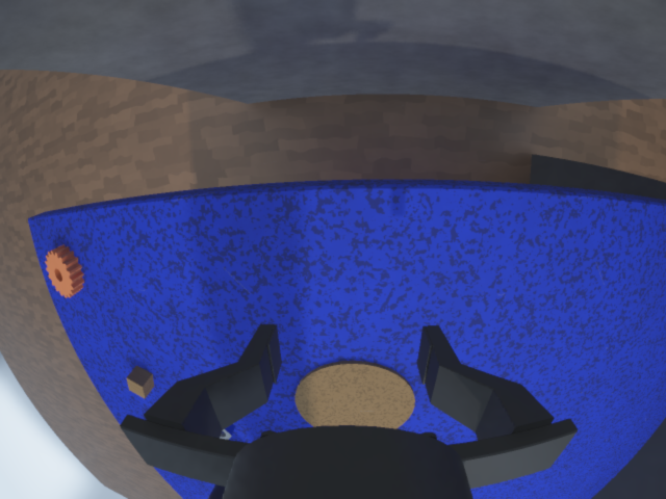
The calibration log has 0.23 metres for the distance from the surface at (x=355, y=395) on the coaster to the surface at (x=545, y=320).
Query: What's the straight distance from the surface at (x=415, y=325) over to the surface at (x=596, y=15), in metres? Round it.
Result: 0.48
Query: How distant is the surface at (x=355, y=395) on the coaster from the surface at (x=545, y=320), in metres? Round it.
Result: 0.23
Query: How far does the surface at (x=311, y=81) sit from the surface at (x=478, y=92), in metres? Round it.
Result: 0.63
